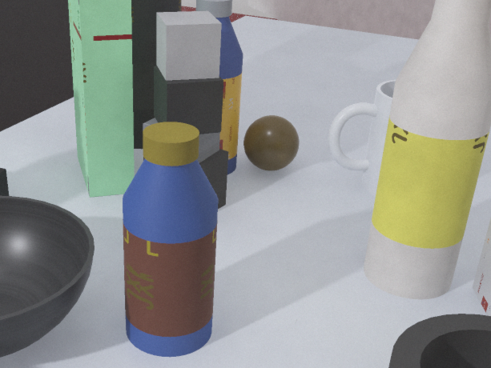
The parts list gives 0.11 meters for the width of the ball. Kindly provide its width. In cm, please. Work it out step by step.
Actual size = 11.0 cm, as given
No estimate is needed, so the answer is 11.0 cm.
